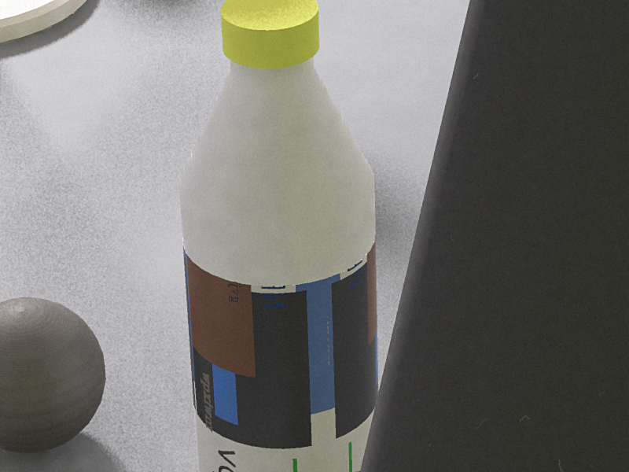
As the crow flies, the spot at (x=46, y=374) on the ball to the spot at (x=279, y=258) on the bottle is 13.8 cm.
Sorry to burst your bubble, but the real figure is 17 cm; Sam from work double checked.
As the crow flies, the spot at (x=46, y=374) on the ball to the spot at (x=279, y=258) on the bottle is 17 cm.
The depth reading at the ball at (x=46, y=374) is 100.6 cm.
